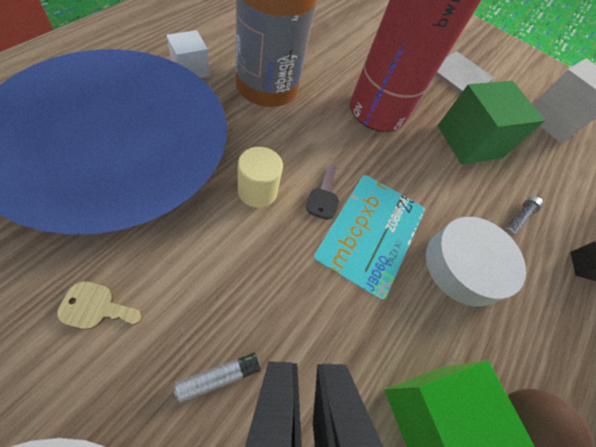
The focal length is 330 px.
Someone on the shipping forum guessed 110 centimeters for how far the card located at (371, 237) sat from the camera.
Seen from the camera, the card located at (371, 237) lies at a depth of 23.7 centimeters.
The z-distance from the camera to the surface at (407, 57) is 22.5 centimeters.
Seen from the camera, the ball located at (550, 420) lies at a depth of 16.3 centimeters.
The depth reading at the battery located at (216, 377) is 16.9 centimeters.
